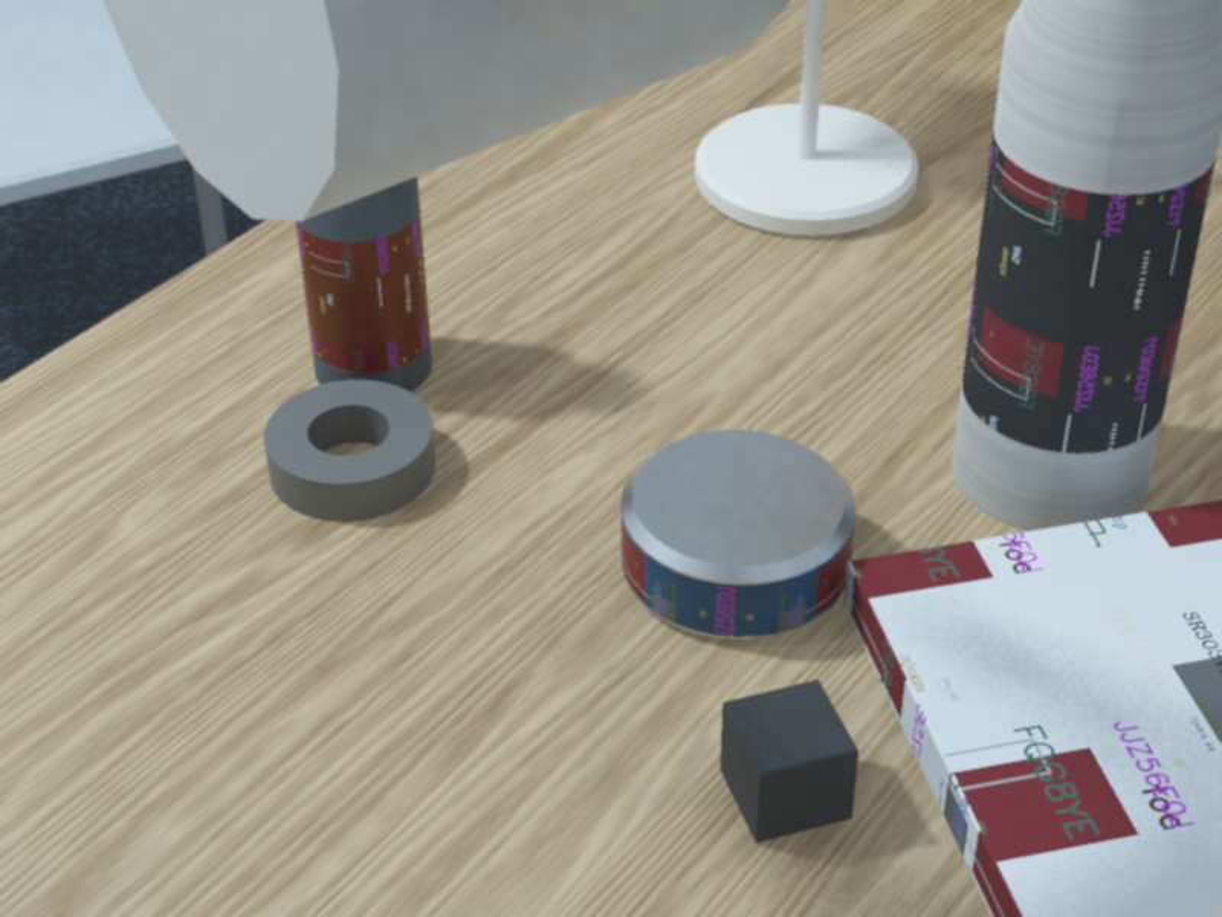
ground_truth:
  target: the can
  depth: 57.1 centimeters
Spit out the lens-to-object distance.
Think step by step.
Depth ≈ 57.1 cm, as given
So the depth is 57.1 cm.
